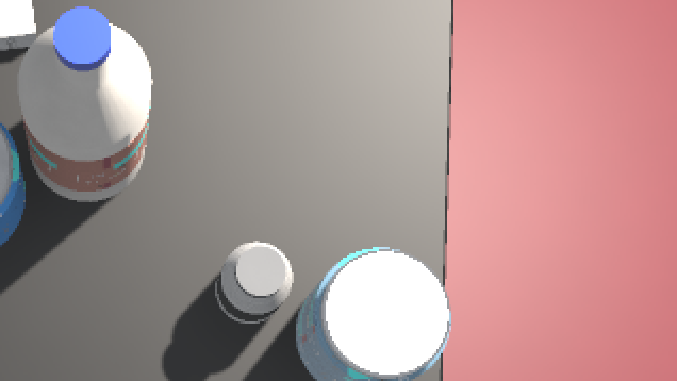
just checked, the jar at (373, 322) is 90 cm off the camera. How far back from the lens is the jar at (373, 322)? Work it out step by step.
Depth = 90.0 cm (given)
There's nothing to calculate: the depth is 90.0 cm.
